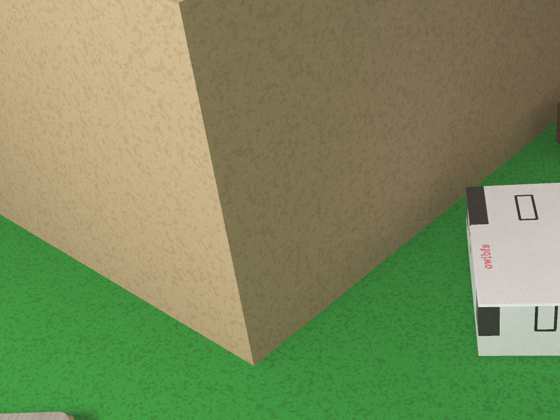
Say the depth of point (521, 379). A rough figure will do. 13 inches
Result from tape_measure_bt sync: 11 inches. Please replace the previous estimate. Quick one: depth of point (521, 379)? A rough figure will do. 11 inches
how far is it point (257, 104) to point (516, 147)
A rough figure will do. 7 inches
